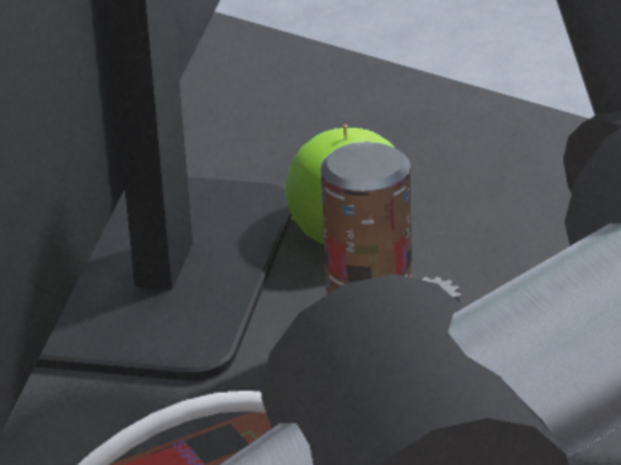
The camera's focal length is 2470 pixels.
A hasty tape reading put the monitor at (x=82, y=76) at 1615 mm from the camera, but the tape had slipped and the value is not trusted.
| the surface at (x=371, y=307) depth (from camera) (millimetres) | 980 |
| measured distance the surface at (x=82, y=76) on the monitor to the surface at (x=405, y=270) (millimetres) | 226 |
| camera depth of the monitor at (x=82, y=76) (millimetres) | 1440 |
